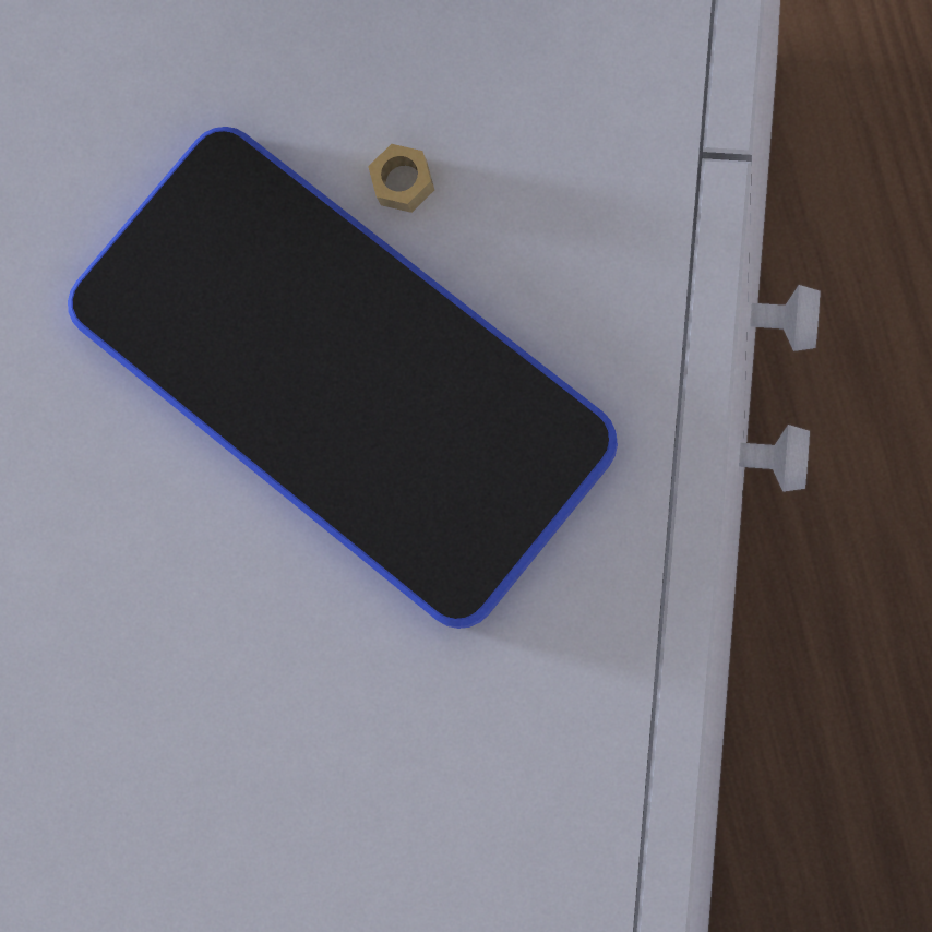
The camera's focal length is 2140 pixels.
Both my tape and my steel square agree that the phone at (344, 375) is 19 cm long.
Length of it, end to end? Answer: 19 cm
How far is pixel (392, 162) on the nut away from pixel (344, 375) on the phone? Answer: 8 cm
